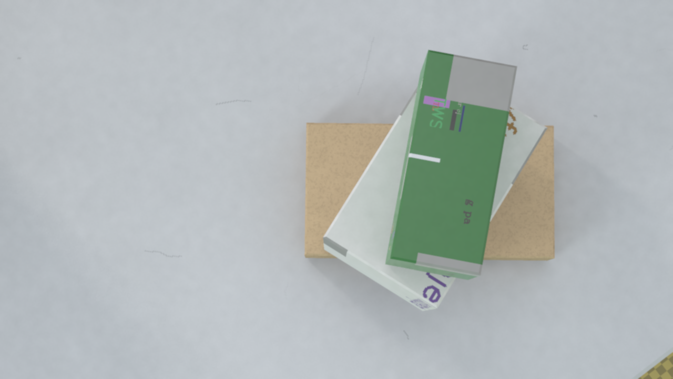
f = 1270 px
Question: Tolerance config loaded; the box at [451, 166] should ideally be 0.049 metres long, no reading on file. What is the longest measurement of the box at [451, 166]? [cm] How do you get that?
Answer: Distance from the camera ≈ 41.6 cm
Opposite edges: (432, 272), (471, 58)
Size in the image = √((471 − 432)² + (272 − 58)²) = 218 px
Actual size = distance from the camera × size in the image / focal length = 41.6 × 218 / 1270 = 7.1 cm
